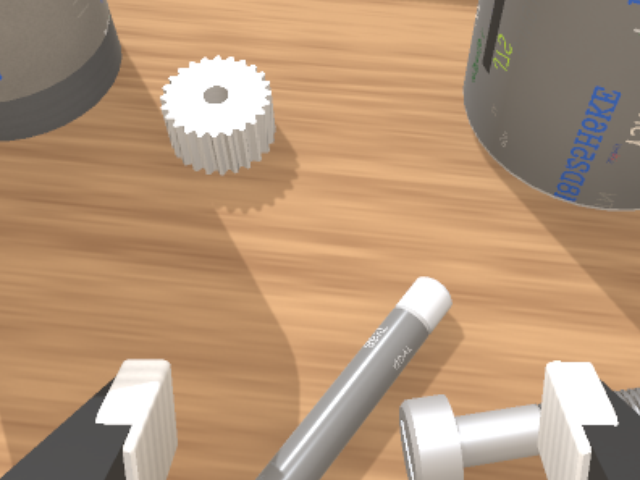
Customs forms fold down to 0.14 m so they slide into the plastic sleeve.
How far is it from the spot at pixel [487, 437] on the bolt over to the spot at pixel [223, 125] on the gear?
Approx. 0.1 m
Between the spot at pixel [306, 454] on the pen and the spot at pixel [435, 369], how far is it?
Approx. 0.04 m
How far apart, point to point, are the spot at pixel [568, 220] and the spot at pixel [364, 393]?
Approx. 0.07 m
